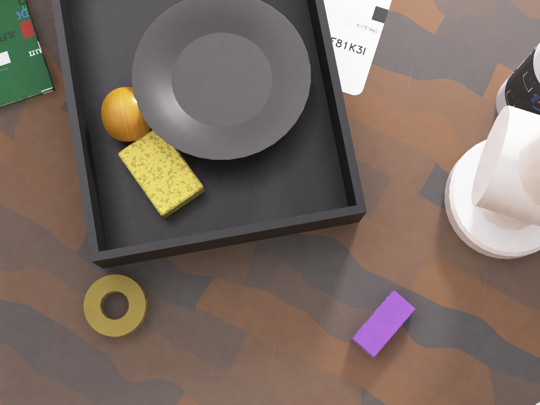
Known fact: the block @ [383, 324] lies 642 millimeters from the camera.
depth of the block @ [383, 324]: 642 millimeters.
